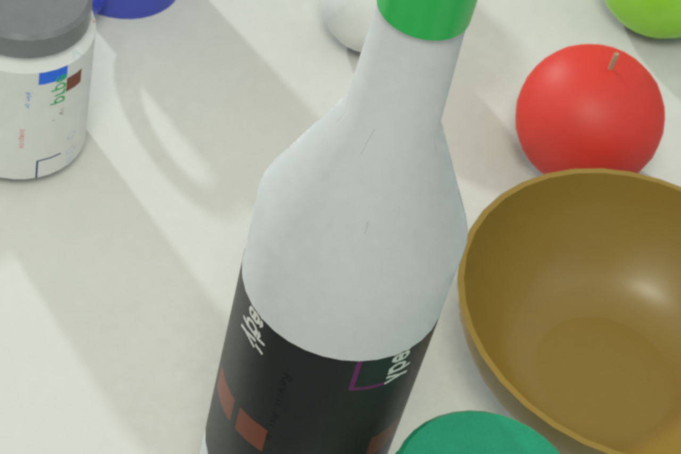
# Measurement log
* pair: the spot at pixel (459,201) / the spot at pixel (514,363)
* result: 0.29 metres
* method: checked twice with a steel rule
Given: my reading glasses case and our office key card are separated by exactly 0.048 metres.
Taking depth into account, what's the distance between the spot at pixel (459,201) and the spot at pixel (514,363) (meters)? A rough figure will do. 0.29 metres
